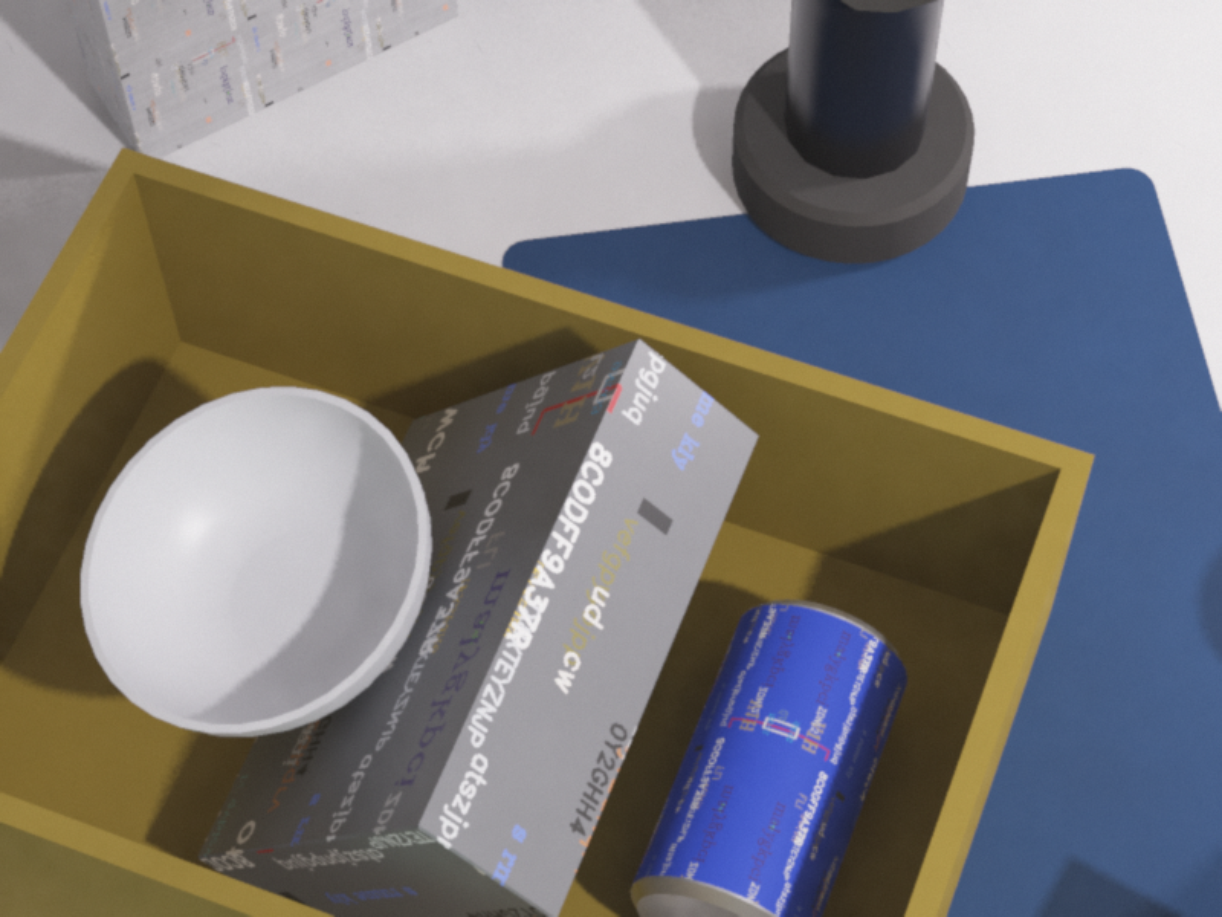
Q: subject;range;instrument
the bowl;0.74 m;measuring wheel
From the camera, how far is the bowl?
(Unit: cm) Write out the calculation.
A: Distance = 74.0 cm, as given
So the depth is 74.0 cm.
